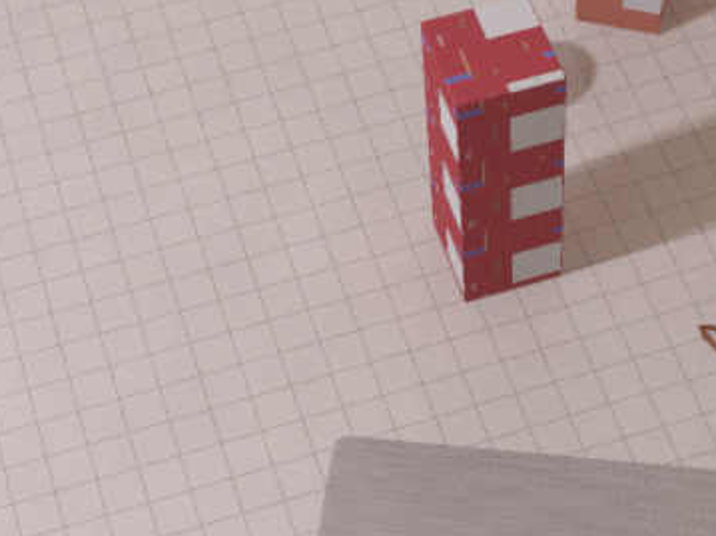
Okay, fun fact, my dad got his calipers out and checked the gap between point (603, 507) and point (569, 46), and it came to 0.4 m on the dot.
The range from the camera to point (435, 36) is 1.3 m.
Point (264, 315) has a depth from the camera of 1.5 m.
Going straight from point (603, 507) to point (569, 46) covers 0.4 m.
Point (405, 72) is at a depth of 1.6 m.
